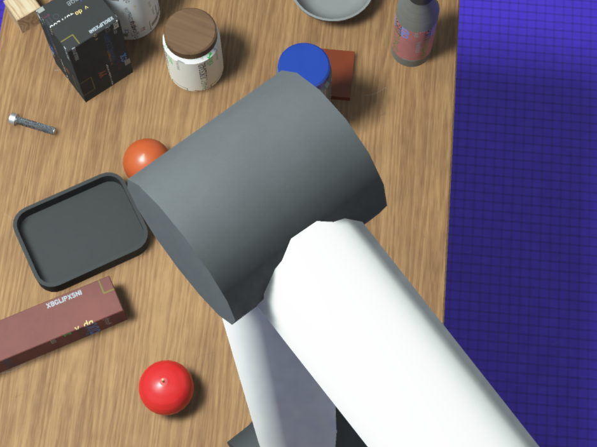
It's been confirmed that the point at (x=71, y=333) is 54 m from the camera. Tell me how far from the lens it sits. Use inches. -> Roughly 54.3 inches. The 54 m figure must have the wrong number or unit.
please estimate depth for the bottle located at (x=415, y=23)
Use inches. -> 56.5 inches
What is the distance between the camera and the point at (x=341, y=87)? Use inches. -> 59.5 inches
